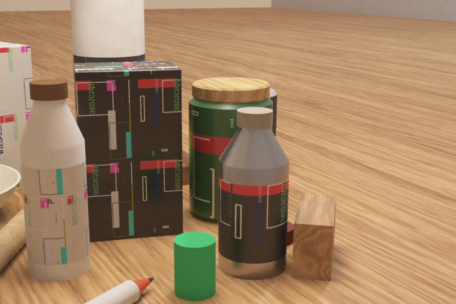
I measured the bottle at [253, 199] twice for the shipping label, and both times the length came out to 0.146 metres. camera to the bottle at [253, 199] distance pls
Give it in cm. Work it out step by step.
Real size = 14.6 cm (given)
Endpoints: (251, 280), (255, 107)
Apparent size = sqrt((255 - 251)^2 + (280 - 107)^2) = 173 px
Focal length ≈ 660 px
Distance from the camera = focal length * real size / apparent size = 660 * 14.6 / 173 = 55.7 cm
